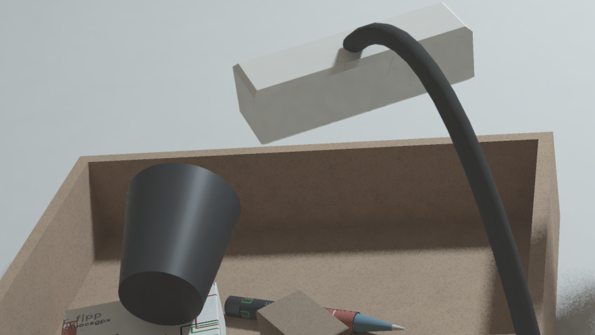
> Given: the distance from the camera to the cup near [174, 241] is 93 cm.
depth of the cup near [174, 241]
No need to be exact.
93 cm
